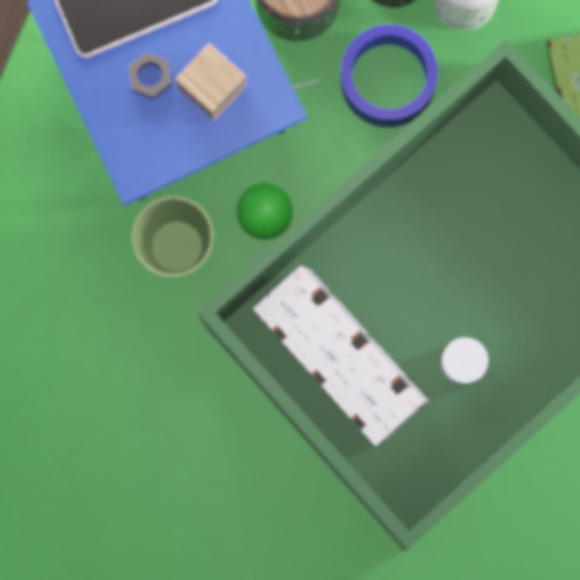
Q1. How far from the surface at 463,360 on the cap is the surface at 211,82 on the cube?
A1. Approximately 0.4 m

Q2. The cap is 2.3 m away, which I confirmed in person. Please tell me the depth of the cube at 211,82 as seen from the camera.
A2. Approximately 2.2 m

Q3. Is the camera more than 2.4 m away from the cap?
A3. No

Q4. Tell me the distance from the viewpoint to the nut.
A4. Approximately 2.3 m

